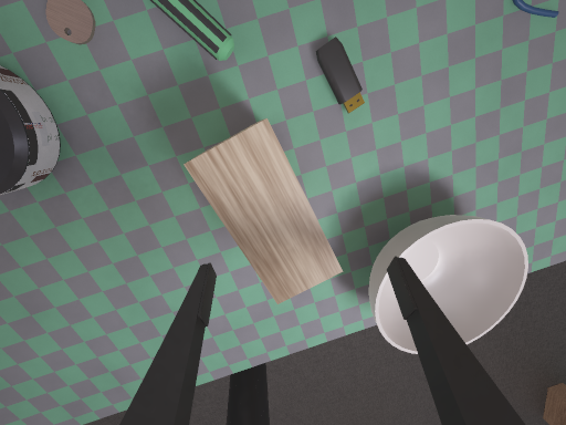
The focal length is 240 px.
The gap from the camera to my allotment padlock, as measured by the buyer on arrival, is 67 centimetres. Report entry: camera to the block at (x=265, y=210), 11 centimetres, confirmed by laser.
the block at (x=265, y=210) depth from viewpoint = 11 centimetres
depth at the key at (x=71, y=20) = 12 centimetres
